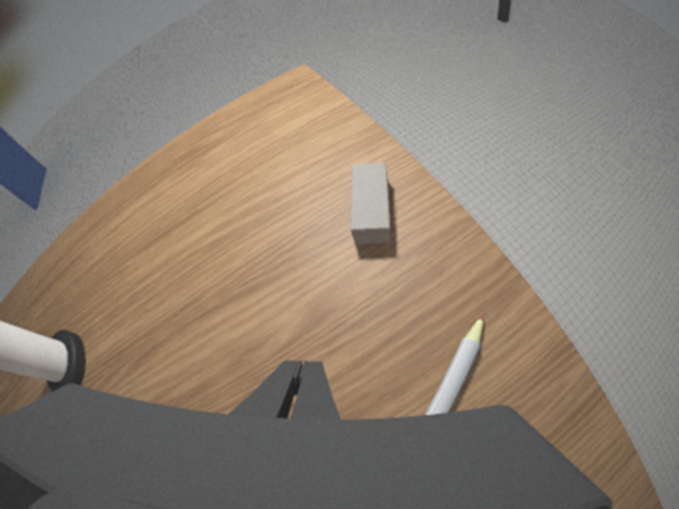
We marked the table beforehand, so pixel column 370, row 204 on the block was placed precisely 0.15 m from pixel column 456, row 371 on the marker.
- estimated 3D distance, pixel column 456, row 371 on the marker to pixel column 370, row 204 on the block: 0.15 m
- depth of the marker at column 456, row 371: 0.207 m
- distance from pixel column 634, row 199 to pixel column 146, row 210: 1.495 m
